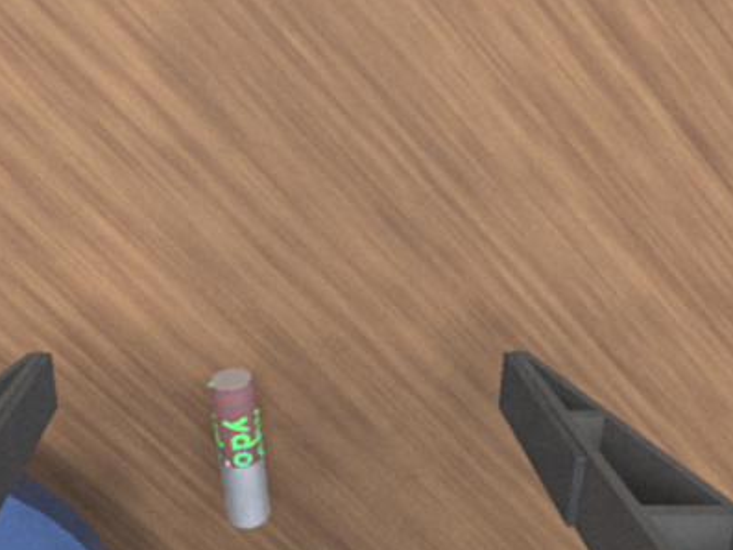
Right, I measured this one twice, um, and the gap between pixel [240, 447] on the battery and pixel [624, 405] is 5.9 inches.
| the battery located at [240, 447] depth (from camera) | 9.4 inches |
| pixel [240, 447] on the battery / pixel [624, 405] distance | 5.9 inches |
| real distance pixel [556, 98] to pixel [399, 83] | 2.1 inches |
